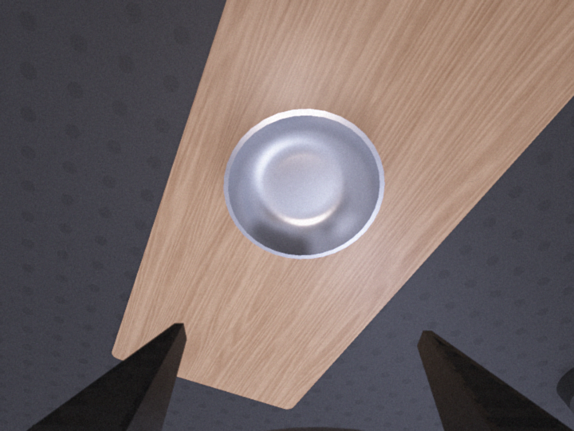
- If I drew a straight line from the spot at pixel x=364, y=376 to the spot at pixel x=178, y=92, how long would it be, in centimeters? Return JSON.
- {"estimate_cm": 33}
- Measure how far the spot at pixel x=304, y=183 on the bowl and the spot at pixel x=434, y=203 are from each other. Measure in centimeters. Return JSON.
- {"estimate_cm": 10}
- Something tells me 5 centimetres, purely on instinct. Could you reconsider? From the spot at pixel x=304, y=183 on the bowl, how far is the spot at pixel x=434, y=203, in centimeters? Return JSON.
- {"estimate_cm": 10}
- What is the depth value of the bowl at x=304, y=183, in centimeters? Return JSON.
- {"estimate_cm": 21}
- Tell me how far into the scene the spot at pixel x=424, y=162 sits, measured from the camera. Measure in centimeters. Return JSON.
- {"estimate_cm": 21}
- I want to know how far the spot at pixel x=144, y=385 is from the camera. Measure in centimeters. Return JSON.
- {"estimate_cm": 9}
